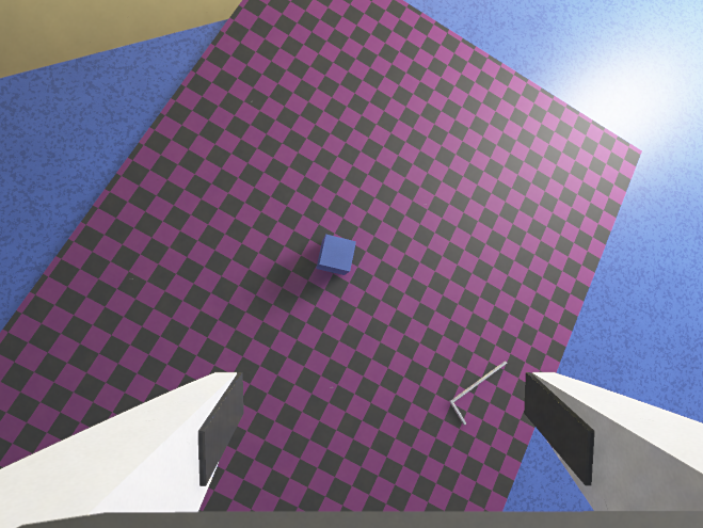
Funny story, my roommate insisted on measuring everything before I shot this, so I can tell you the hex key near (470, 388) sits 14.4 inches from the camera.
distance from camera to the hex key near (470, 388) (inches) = 14.4
